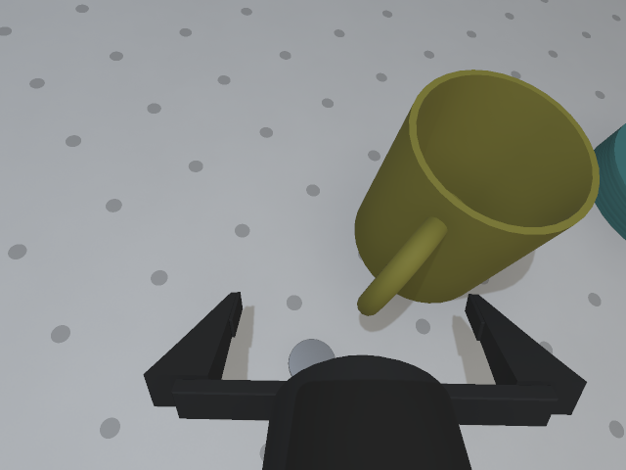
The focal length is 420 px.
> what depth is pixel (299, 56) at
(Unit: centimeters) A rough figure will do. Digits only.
29
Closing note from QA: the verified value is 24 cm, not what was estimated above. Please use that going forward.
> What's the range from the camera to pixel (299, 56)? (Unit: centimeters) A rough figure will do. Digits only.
24
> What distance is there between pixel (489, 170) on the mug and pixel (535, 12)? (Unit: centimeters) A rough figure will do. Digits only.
19
